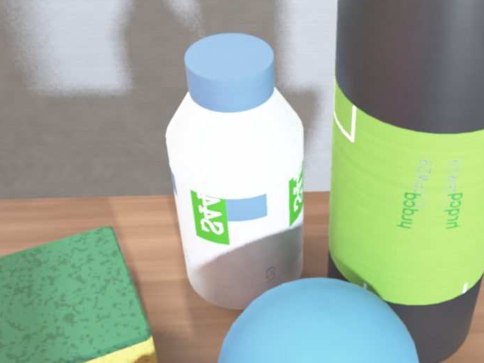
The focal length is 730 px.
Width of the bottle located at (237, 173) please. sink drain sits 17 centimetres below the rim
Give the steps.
Distance from the camera ≈ 26.8 cm
Edge pixels: (171, 173), (303, 169)
Apparent size = √((303 − 171)² + (173 − 169)²) = 132 px
Real size = distance from the camera × apparent size ÷ focal length = 26.8 × 132 ÷ 730 = 4.8 cm
